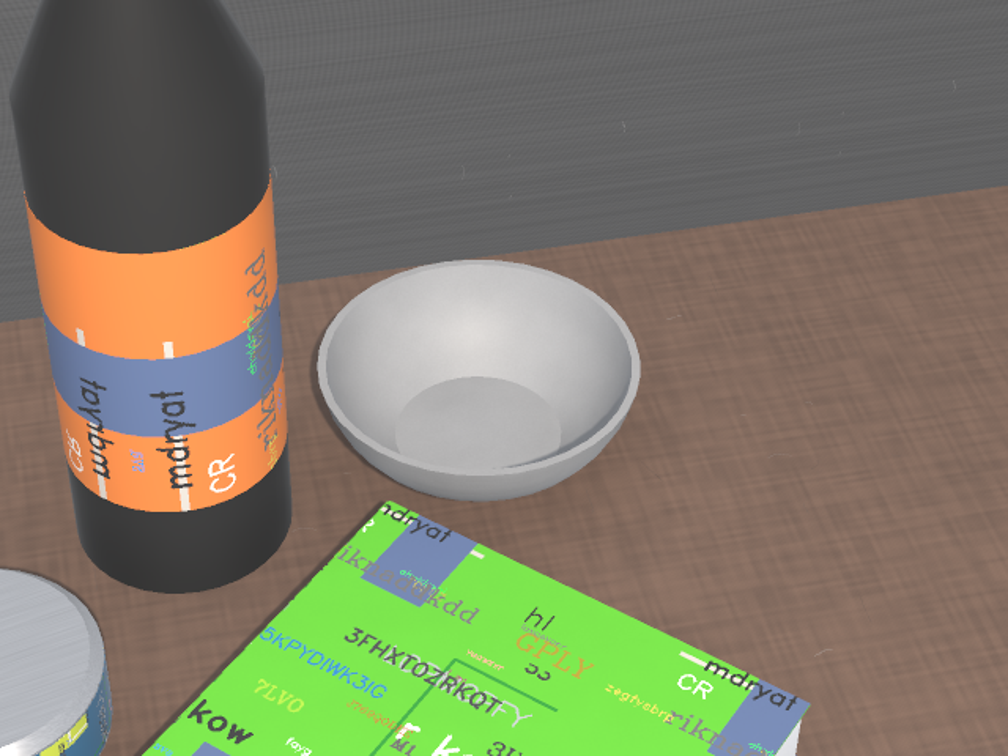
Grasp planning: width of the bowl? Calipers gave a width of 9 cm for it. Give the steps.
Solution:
Real size ≈ 9.0 cm (from the question)
Answer: 9.0 cm
